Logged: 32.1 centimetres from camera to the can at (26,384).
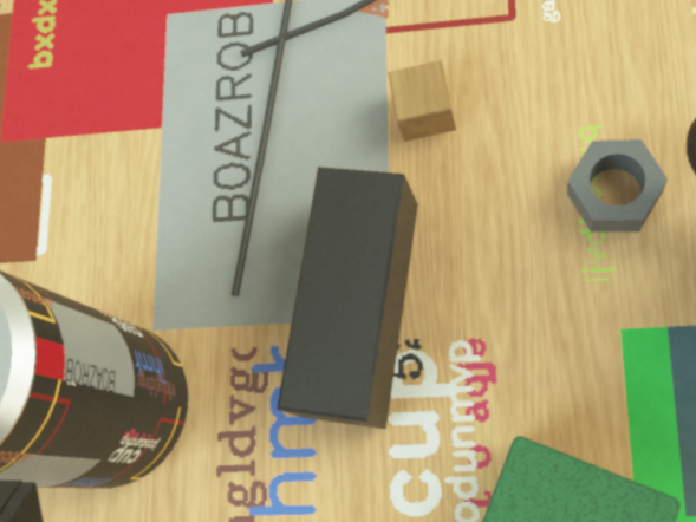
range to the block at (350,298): 40.7 centimetres.
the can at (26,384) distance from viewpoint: 32.1 centimetres.
